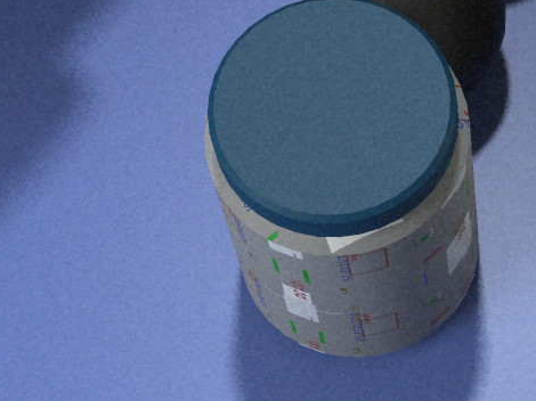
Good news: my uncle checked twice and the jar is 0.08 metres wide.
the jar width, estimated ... 0.08 metres
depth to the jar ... 0.77 metres
